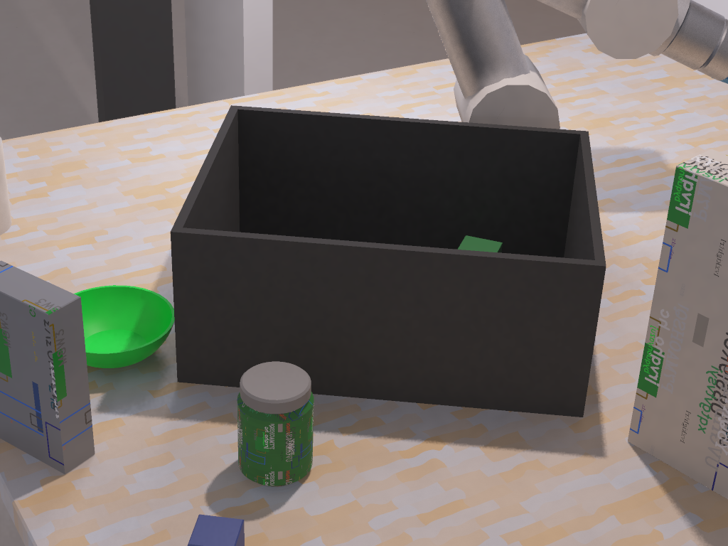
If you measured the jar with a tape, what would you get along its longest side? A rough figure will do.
11 cm
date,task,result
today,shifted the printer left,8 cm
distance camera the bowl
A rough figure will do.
134 cm
